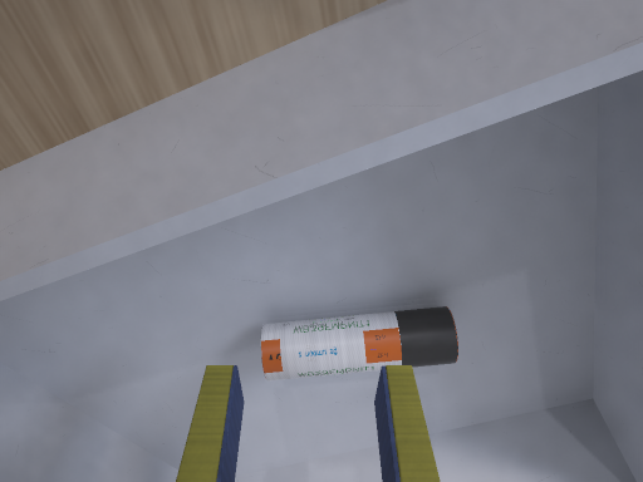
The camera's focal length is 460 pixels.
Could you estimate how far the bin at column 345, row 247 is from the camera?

153 mm

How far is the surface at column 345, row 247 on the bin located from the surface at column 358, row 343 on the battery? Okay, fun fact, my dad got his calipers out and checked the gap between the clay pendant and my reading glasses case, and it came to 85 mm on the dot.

35 mm

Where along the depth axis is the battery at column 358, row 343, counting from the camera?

162 mm

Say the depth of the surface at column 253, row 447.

252 mm

